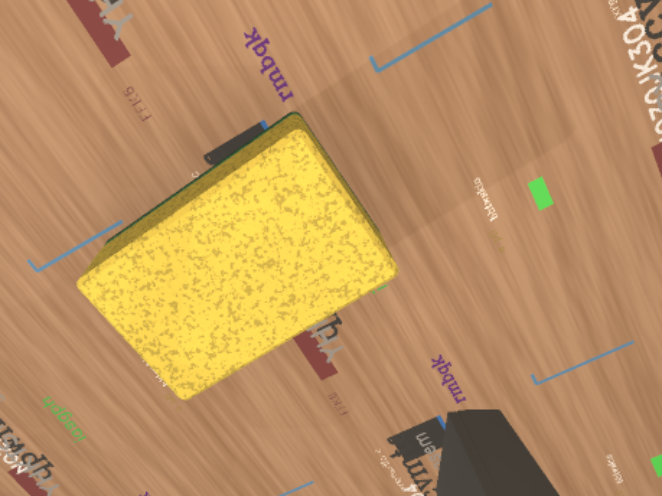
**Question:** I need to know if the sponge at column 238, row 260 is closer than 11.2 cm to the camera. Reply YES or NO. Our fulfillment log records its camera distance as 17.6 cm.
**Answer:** NO

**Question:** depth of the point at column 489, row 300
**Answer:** It's 23.7 cm away.

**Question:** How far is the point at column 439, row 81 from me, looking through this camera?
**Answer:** 19.7 cm.

